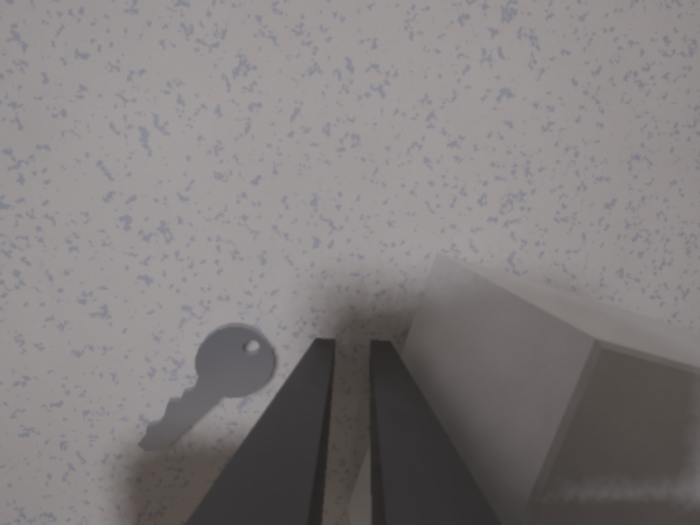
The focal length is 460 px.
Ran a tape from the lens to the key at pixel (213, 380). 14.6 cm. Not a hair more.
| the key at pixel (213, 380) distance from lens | 14.6 cm. |
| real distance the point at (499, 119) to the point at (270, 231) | 8.1 cm. |
